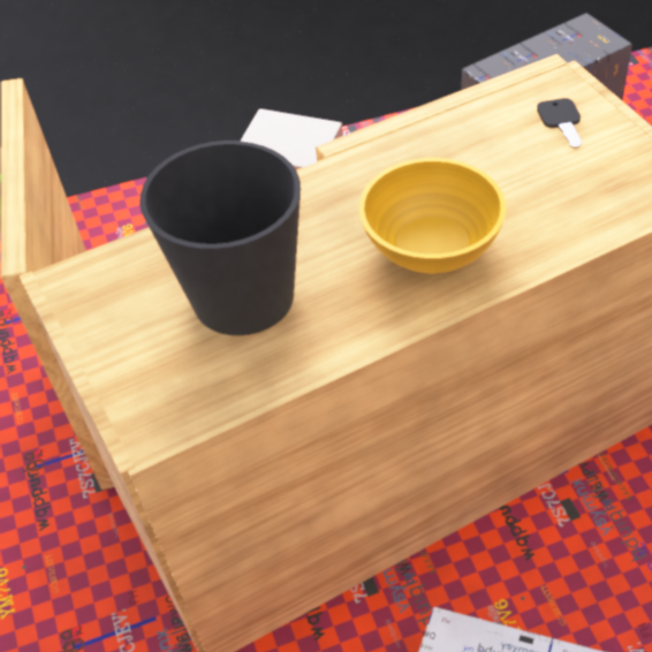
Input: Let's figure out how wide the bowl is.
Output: For the bowl, the width is 83 millimetres.
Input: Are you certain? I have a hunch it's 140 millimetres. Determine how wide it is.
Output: The bowl has a width of 83 millimetres.
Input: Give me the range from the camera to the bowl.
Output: The camera depth at the bowl is 637 millimetres.
